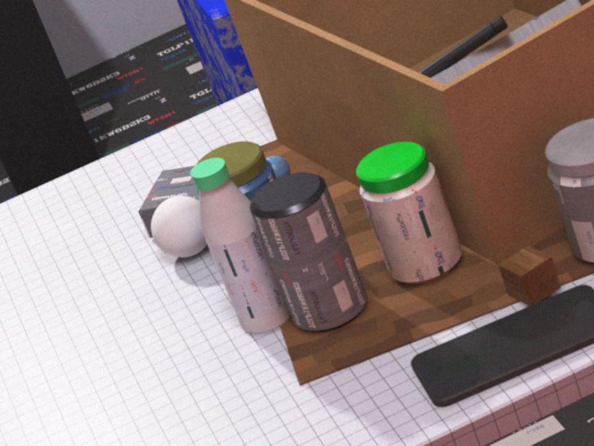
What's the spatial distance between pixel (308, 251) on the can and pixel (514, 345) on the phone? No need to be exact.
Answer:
Roughly 0.2 meters
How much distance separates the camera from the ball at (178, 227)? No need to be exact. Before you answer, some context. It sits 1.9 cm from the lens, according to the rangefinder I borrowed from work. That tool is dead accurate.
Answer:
1.9 cm can't be right. It looks like about 1.9 meters.
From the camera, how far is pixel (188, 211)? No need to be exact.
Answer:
Roughly 1.9 meters
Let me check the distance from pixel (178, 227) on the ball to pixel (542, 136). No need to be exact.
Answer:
Roughly 0.4 meters
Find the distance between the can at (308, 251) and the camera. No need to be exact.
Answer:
Roughly 1.7 meters
